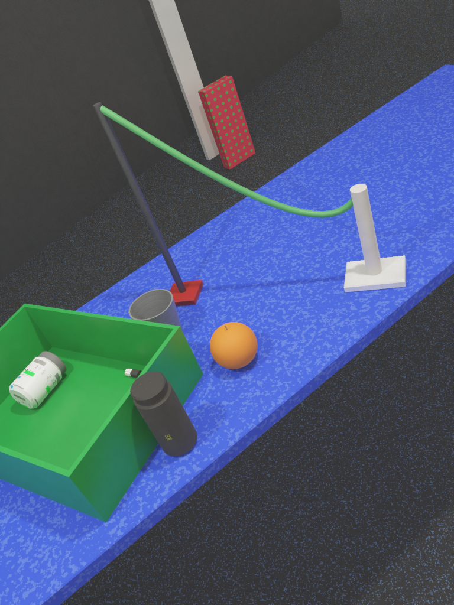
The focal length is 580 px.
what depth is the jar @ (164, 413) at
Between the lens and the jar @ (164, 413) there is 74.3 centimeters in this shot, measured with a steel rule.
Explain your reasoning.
Distance from the camera = 74.3 cm (from the question)
So the depth is 74.3 cm.
